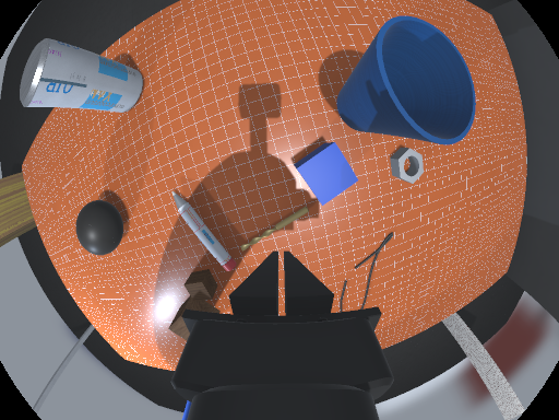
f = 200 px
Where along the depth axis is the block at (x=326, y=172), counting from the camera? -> Somewhere near 14.8 centimetres.
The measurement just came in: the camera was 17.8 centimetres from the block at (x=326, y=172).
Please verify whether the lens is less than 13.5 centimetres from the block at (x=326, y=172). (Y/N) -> N
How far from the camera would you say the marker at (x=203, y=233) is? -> The depth is 22.8 centimetres.
